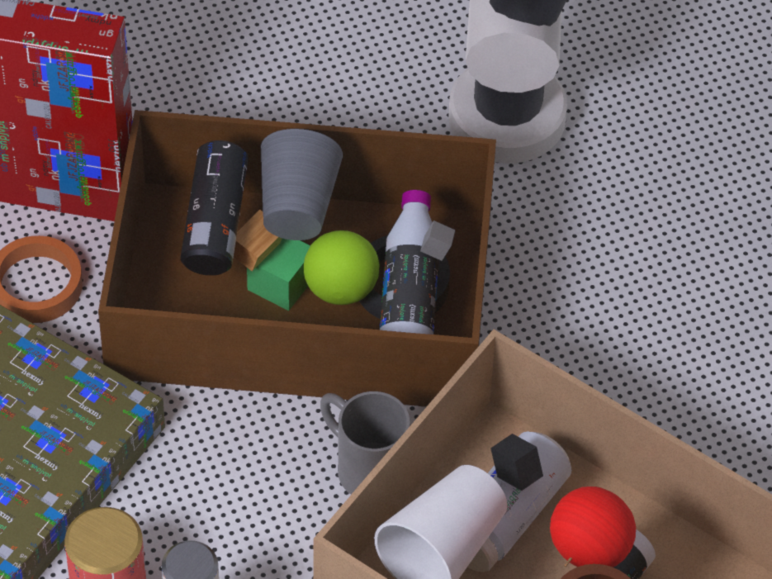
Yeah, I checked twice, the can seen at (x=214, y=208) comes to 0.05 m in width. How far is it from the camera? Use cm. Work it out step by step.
Actual size ≈ 5.0 cm (as stated)
Opposite edges: (189, 204), (239, 211)
Apparent size = √((239 - 189)² + (211 - 204)²) = 50 px
Focal length ≈ 3000 px
Depth = focal length · actual size / apparent size = 3000 · 5.0 / 50 = 300.0 cm
